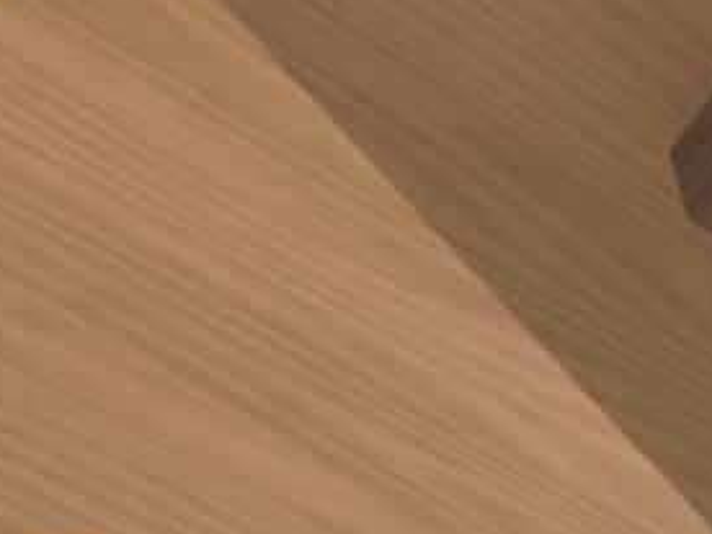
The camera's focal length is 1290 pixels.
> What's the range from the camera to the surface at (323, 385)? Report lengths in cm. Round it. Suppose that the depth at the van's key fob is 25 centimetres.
28 centimetres
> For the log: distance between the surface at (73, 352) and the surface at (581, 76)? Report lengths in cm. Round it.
12 centimetres
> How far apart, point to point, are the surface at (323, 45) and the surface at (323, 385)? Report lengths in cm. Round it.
8 centimetres
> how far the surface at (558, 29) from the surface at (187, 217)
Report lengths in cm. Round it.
8 centimetres
